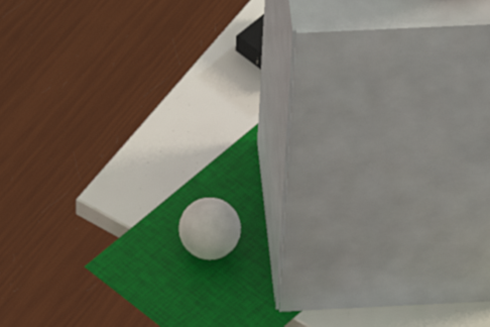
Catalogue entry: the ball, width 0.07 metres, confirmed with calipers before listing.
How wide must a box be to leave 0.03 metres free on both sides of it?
0.13 metres
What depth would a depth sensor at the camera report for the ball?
4.86 metres
